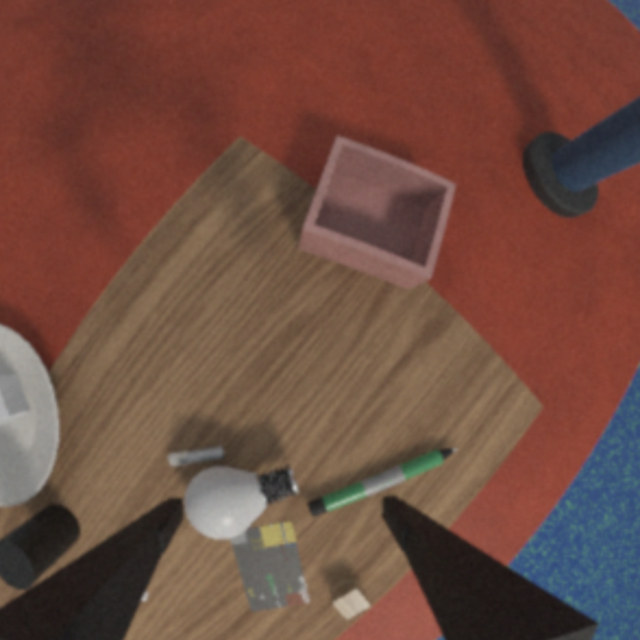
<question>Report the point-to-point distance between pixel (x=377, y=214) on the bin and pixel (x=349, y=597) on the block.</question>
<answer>31.7 centimeters</answer>
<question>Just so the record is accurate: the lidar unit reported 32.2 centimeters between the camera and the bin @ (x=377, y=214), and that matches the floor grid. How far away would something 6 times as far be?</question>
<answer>193.2 centimeters</answer>
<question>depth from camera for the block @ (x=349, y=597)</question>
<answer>27.1 centimeters</answer>
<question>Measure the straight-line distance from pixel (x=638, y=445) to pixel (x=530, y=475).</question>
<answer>131 centimeters</answer>
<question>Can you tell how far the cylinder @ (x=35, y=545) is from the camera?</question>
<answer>20.6 centimeters</answer>
